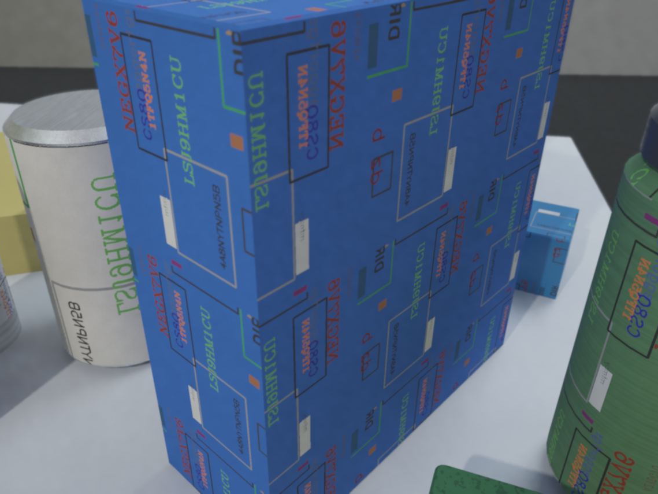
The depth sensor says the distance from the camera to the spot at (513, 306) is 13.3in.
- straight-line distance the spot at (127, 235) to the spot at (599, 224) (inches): 13.8
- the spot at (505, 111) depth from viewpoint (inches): 8.4
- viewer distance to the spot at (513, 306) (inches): 13.3
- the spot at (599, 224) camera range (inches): 16.7
